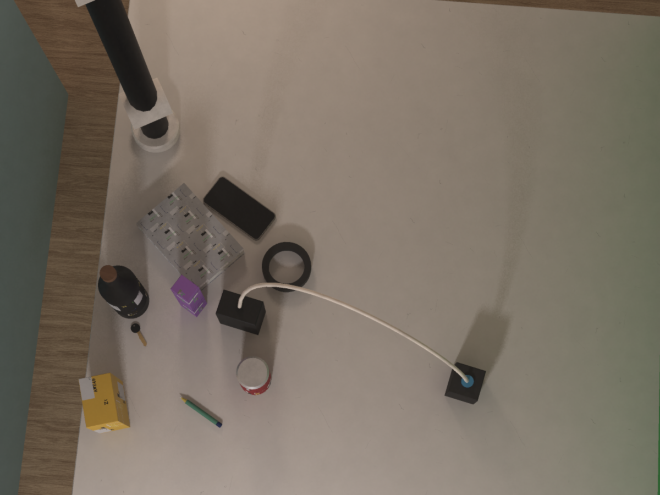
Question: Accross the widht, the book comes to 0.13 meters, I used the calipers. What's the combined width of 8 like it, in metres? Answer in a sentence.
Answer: That would be 1.04 meters.

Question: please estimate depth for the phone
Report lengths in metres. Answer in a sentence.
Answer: It's 2.56 meters away.

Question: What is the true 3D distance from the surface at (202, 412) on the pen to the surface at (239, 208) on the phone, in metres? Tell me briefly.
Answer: 0.43 meters

